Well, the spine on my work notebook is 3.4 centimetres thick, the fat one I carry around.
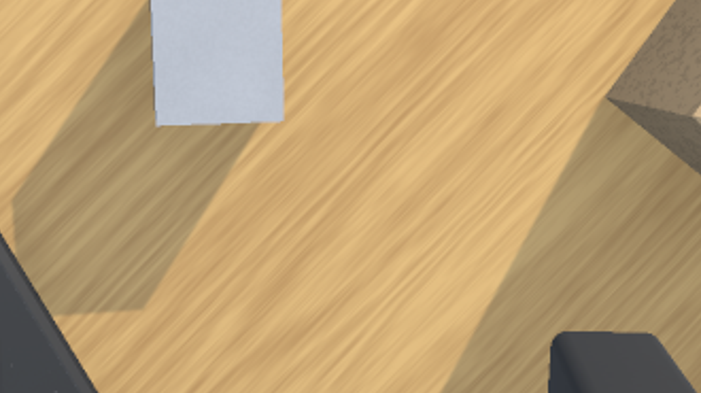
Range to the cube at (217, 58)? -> Looks like 20.6 centimetres.
